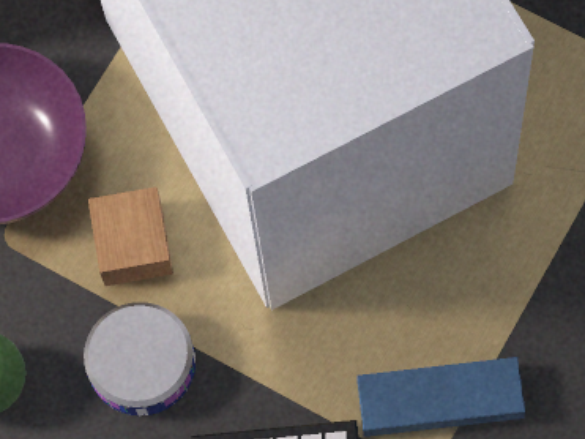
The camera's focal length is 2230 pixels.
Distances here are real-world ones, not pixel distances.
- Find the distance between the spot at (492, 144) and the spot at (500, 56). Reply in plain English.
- That's roughly 16 cm.
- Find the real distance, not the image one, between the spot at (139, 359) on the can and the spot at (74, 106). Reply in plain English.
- That's roughly 22 cm.
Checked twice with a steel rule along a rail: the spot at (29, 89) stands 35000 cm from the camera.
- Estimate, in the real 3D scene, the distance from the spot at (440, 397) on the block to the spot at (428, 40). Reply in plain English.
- They're about 31 cm apart.
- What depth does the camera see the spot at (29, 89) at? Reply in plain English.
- That 35000 cm doesn't fit this picture. I'd estimate 183 cm.
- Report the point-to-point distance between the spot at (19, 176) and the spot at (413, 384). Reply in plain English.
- ~37 cm
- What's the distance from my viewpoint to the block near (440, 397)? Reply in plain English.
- Close to 172 cm.
